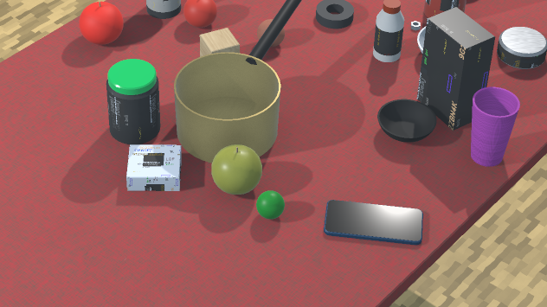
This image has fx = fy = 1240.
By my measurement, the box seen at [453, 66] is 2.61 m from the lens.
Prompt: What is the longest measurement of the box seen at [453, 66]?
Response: approximately 0.25 m

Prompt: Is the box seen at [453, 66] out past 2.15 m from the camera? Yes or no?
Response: yes

